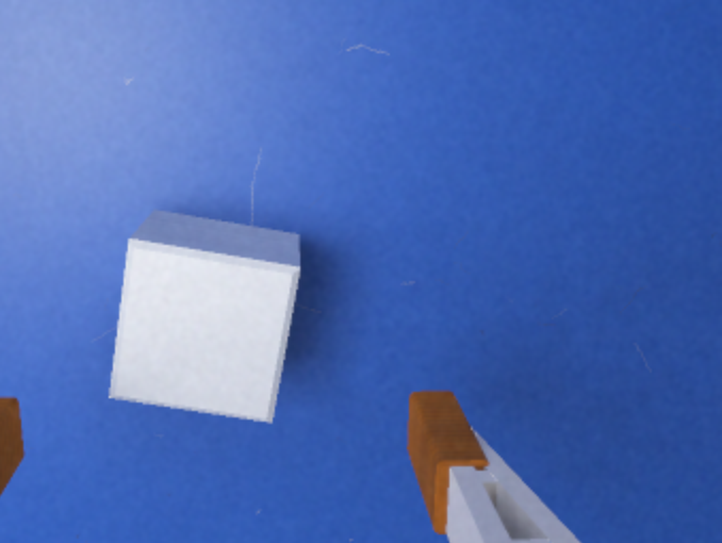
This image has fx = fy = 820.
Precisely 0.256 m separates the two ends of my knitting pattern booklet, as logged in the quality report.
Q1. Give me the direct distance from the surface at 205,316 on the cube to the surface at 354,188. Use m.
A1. 0.045 m

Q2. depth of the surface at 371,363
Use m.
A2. 0.18 m

